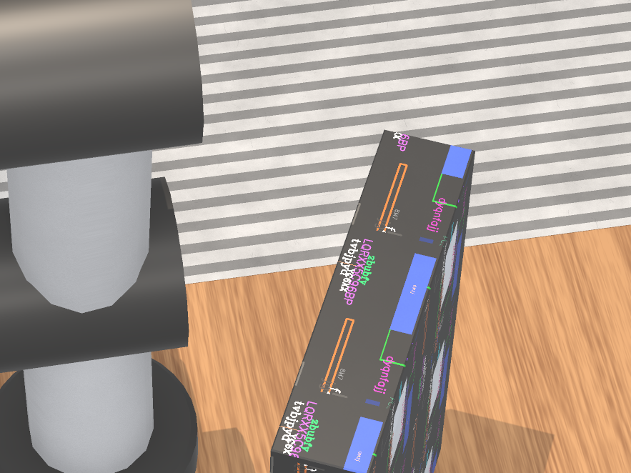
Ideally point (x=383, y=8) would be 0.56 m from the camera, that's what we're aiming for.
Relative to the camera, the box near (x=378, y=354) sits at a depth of 1.41 m.
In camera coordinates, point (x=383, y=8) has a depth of 2.96 m.
